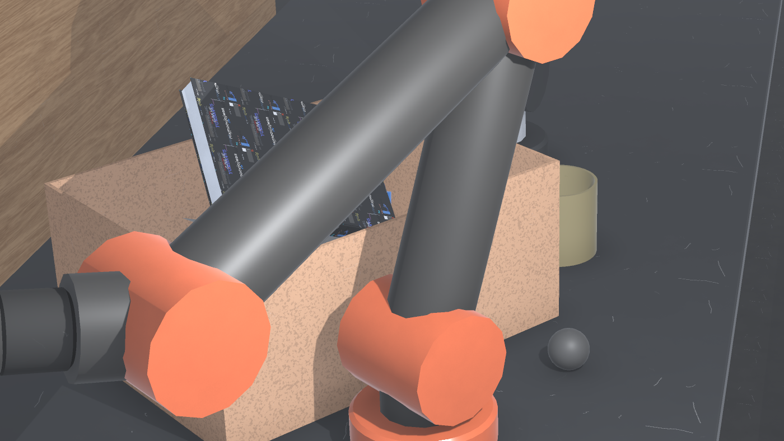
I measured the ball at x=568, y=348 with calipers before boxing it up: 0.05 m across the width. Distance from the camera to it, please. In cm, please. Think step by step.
Actual size = 5.0 cm, as given
Endpoints: (547, 348), (589, 348)
Apparent size = 589 - 547 = 42 px
Focal length: about 1690 px
Depth = focal length * actual size / apparent size = 1690 * 5.0 / 42 = 201.2 cm
